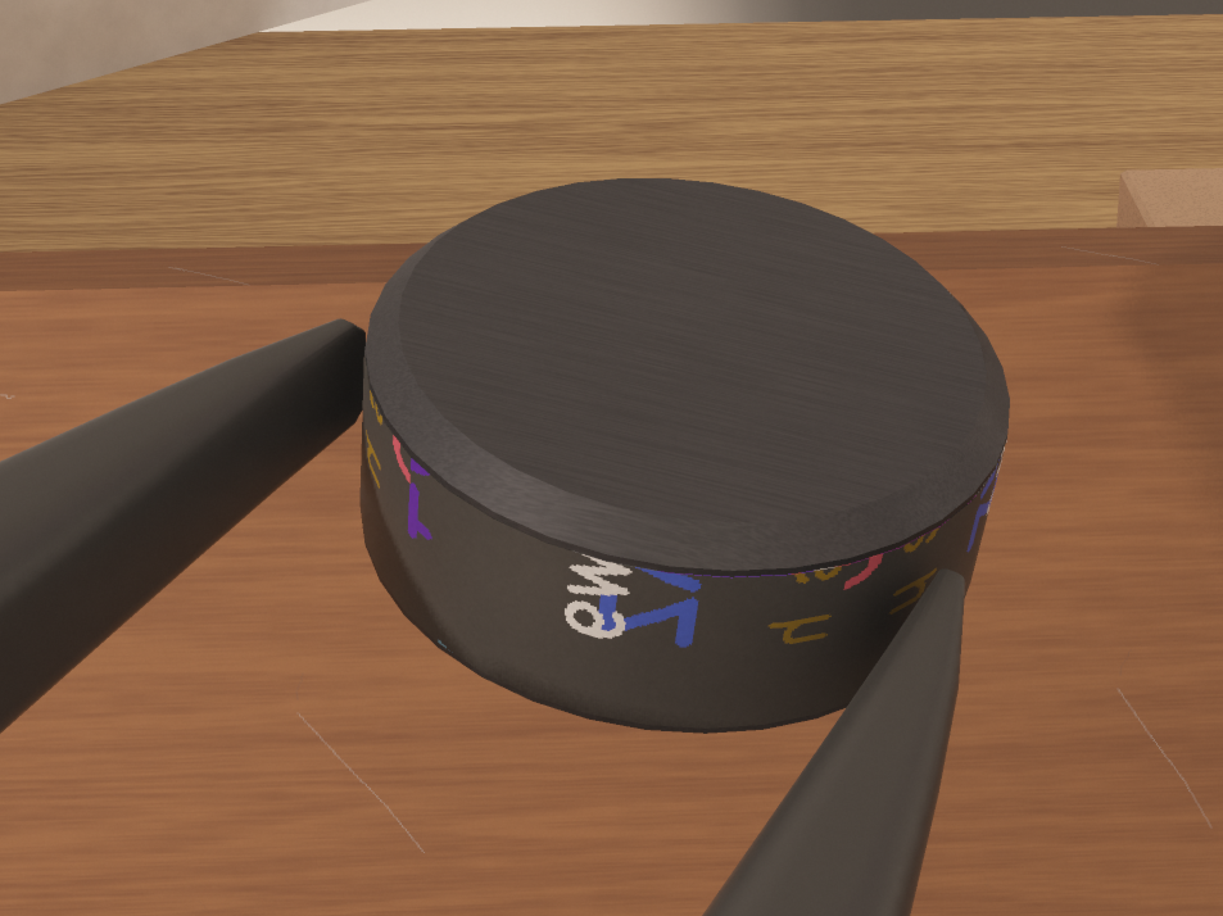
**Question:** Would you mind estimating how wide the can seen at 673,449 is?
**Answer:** I'd say 0.081 m.

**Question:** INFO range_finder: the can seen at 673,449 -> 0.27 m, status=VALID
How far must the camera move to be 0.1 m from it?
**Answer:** Going by the figure you gave, it's 0.17 m.

